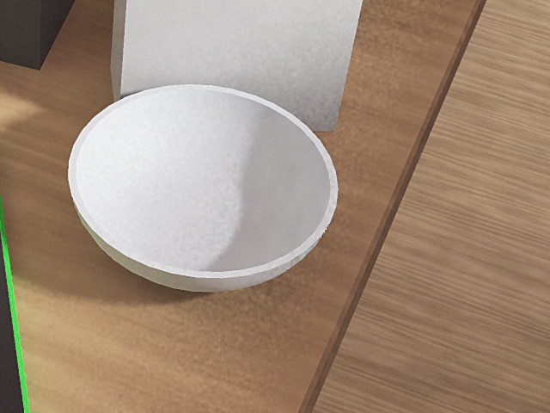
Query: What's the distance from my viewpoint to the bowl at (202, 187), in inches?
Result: 24.5 inches
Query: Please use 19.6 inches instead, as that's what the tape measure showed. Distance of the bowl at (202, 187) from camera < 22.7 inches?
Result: yep
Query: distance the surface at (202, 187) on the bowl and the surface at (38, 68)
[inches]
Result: 3.2 inches
